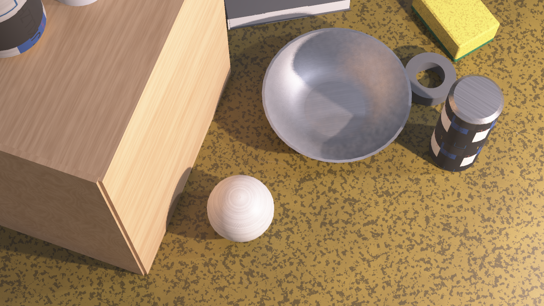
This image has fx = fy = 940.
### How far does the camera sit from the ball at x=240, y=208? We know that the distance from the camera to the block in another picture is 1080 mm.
Around 922 mm.

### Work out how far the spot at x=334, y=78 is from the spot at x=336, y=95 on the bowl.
Around 20 mm.

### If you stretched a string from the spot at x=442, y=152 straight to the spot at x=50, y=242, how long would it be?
Around 419 mm.

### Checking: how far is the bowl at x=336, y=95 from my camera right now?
Around 1038 mm.

